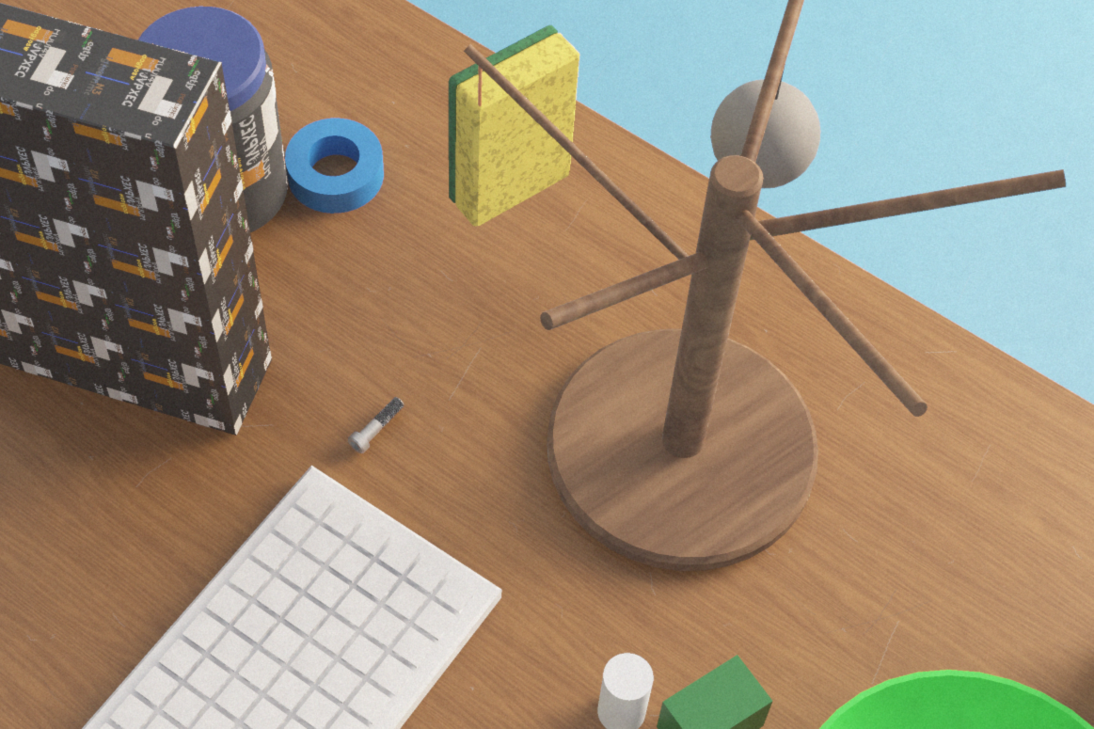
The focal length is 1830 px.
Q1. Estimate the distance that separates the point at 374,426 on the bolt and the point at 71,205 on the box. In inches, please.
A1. 9.1

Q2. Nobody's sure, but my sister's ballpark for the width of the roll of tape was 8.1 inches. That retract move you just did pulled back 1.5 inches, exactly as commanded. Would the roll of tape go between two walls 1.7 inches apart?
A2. No.

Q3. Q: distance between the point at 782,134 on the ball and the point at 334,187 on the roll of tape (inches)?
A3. 11.1

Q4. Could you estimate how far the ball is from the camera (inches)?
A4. 39.2

